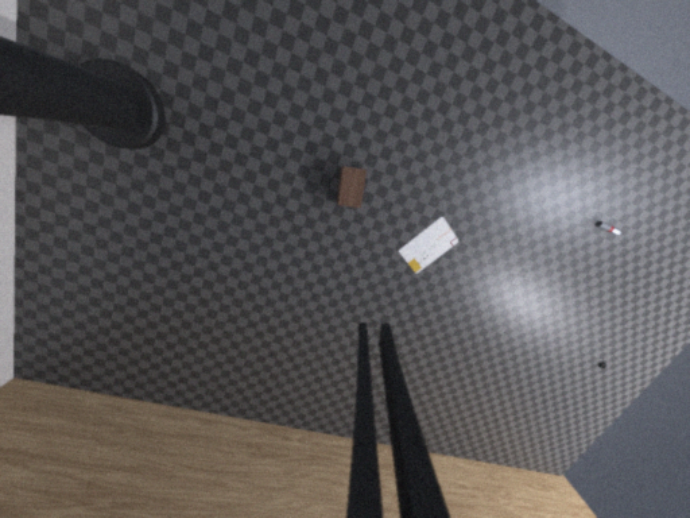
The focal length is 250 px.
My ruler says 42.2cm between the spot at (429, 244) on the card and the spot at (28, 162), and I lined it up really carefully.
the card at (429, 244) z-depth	31.8cm
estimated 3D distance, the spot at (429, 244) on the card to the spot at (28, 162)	42.2cm
